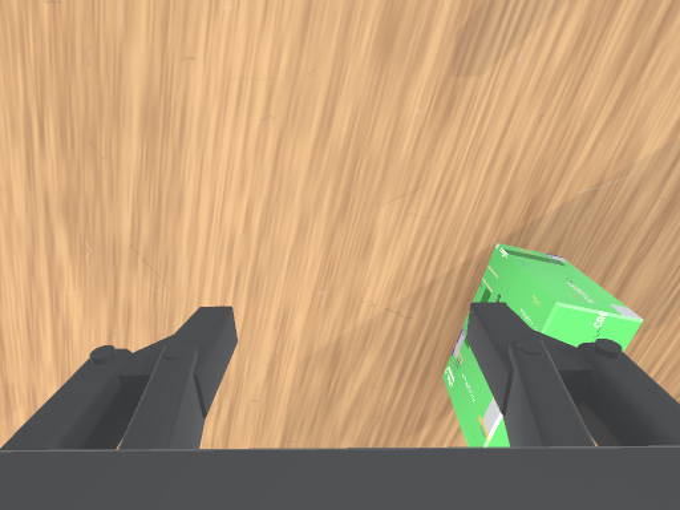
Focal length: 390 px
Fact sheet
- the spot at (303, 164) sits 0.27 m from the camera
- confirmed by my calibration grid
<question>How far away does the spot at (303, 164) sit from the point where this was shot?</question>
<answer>0.27 m</answer>
